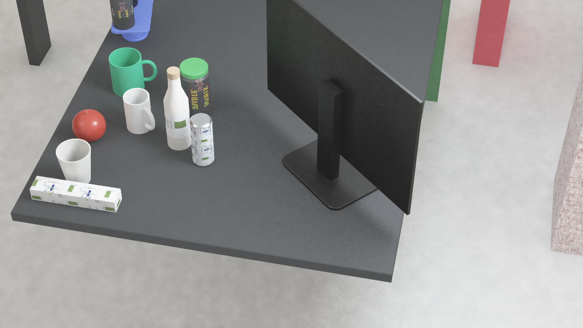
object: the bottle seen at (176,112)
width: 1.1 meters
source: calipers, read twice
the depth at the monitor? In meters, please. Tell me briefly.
About 2.46 meters from the camera.

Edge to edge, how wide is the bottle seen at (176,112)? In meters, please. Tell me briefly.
That 1.1 meters doesn't fit this picture. I'd estimate 0.06 meters.

